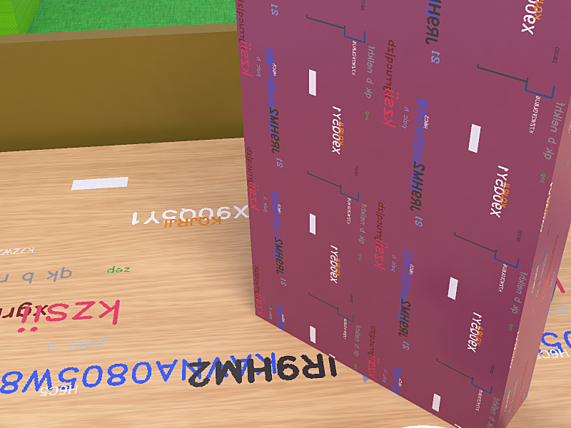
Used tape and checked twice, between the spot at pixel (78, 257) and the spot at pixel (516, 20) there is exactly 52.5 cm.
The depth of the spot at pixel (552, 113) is 42.4 cm.
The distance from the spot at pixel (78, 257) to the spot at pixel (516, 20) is 52.5 cm.
